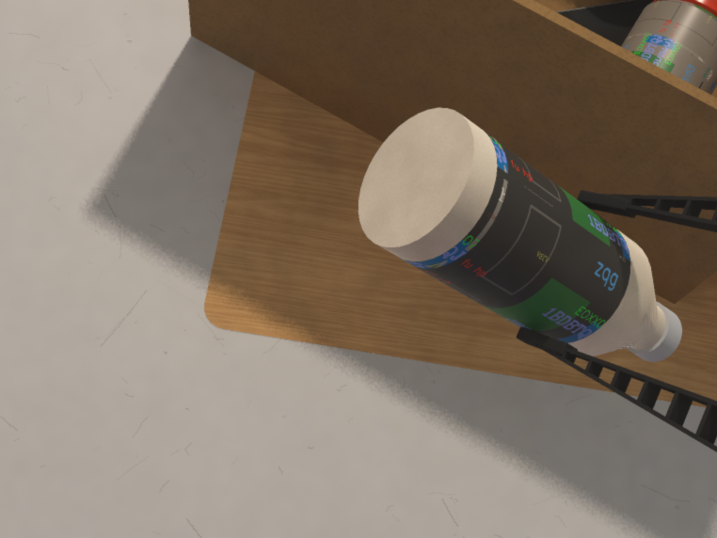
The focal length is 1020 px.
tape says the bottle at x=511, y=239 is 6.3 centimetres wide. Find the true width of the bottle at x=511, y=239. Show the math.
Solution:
True size ≈ 6.3 cm (from the question)
There's nothing to calculate: the width is 6.3 cm.
